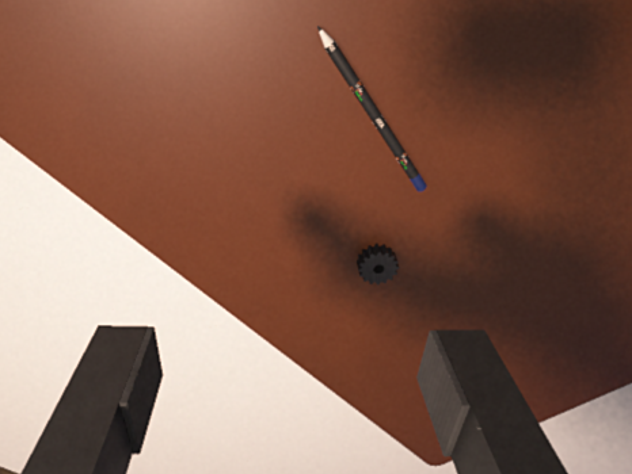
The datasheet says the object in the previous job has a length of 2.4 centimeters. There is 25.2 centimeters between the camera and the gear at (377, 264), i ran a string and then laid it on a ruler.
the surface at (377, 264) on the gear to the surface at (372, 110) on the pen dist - 8.8 centimeters.
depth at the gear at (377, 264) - 25.2 centimeters.
